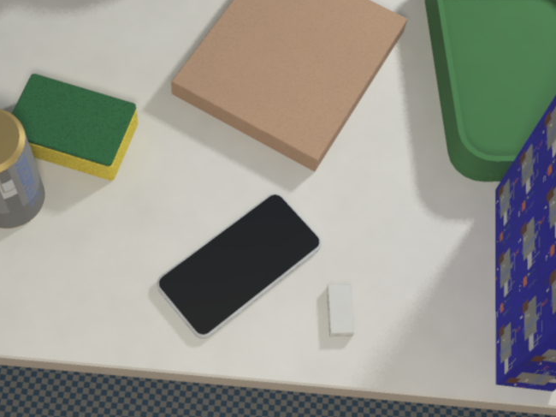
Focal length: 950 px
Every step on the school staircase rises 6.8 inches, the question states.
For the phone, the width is 2.9 inches.
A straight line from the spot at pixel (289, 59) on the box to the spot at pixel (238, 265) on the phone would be 9 inches long.
